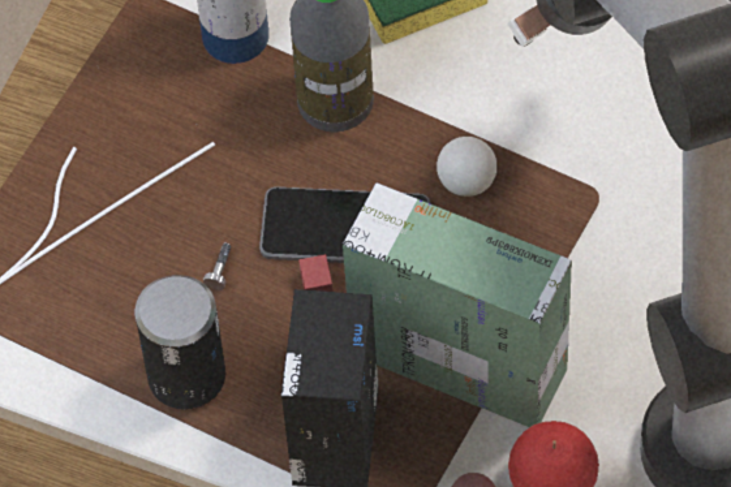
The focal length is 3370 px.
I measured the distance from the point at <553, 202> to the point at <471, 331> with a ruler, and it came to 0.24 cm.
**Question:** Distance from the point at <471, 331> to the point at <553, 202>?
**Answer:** That 0.24 cm doesn't fit this picture. I'd estimate 0.24 m.

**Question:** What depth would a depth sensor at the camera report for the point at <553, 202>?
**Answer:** About 2.91 m from the camera.

